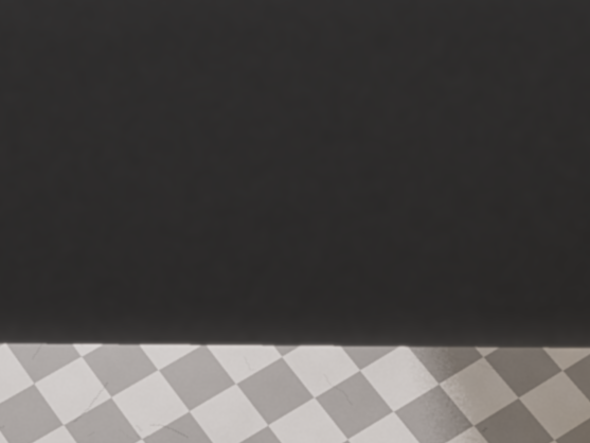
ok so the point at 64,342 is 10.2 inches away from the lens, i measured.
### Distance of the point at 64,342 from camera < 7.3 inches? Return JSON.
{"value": false}

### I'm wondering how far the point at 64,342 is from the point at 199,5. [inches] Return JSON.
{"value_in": 2.3}

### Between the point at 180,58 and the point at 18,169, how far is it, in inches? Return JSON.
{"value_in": 0.9}

